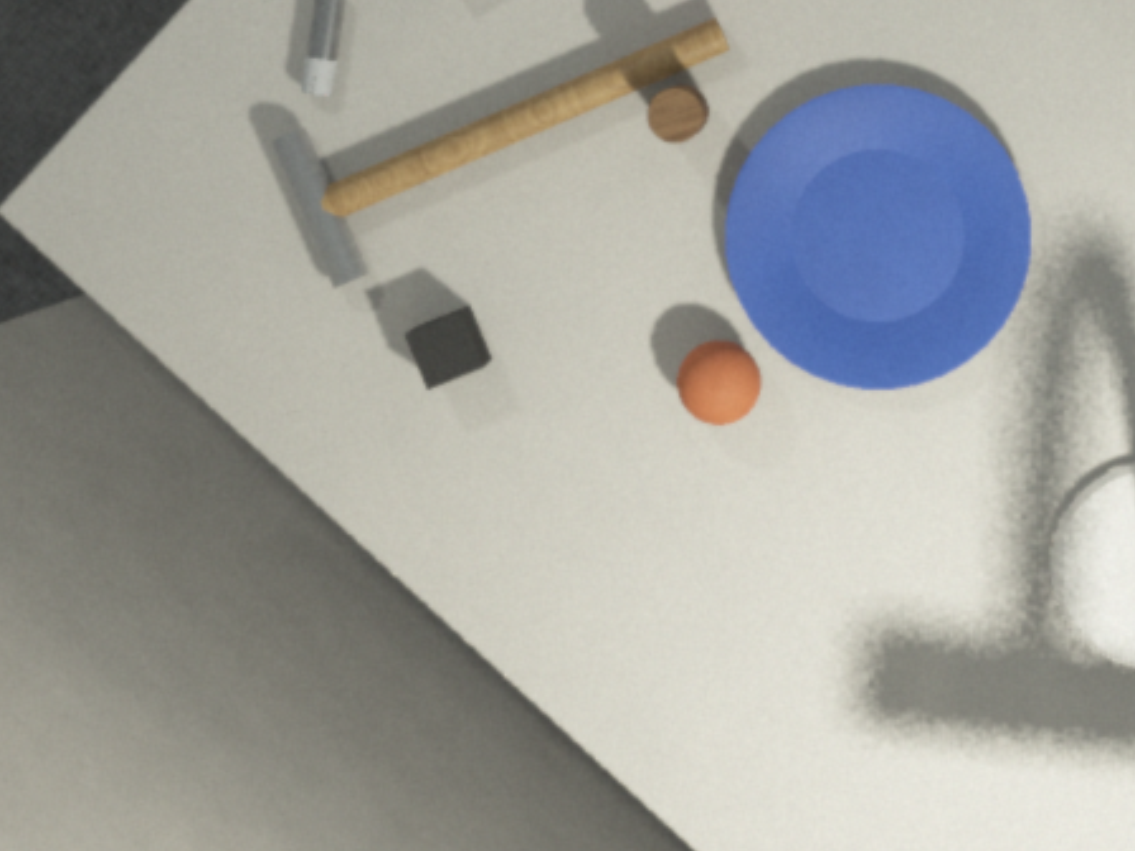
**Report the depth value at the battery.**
4.8ft

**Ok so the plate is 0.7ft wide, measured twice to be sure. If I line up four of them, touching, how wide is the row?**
2.8ft

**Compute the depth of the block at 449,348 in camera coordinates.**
4.9ft

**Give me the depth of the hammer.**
4.9ft

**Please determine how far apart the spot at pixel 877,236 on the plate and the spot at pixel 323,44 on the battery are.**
1.4ft

